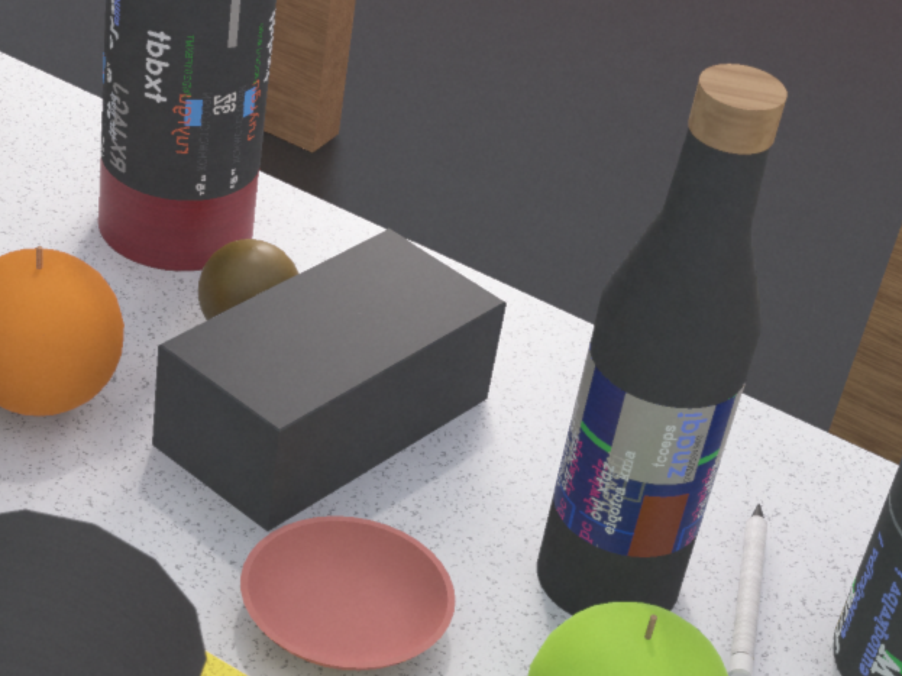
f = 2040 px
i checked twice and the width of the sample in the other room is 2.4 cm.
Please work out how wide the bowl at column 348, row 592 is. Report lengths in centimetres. 8.4
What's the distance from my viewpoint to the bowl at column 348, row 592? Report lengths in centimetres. 81.6
